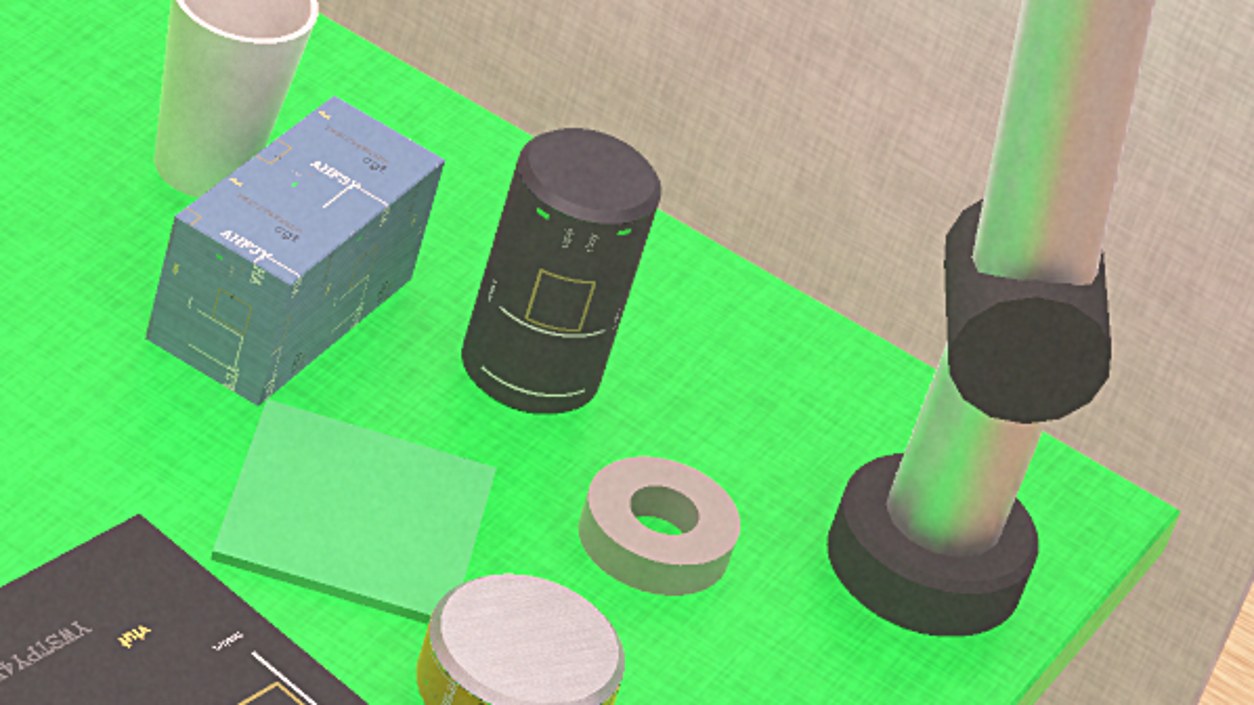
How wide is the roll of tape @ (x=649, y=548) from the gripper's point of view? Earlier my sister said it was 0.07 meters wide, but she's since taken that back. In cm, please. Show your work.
Distance from the camera ~ 208.9 cm
Endpoints: (585, 500), (731, 552)
Size in pixels = sqrt((731 - 585)**2 + (552 - 500)**2) = 155 px
Focal length ~ 4710 px
True size = distance from the camera * size in pixels / focal length = 208.9 * 155 / 4710 = 6.9 cm
